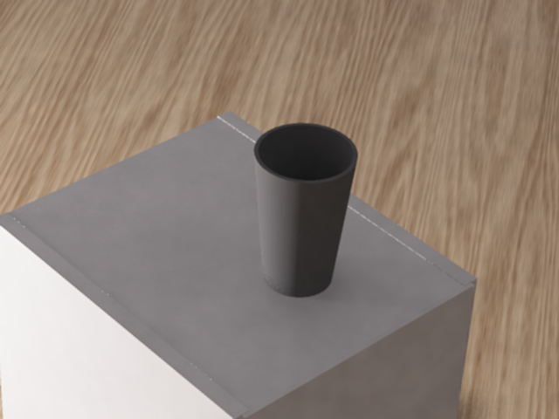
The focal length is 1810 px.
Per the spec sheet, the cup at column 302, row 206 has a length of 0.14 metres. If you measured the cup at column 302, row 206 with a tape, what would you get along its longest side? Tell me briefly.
0.14 metres end to end.

